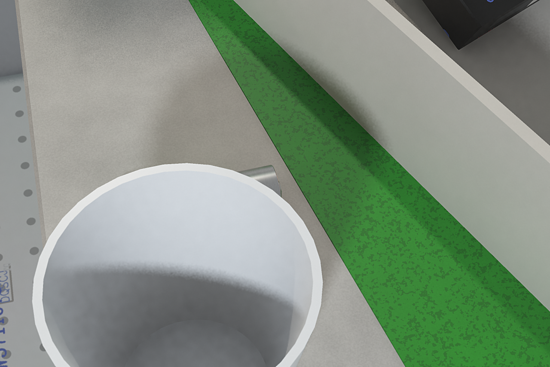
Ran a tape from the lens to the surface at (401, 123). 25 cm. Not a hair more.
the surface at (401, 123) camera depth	25 cm.
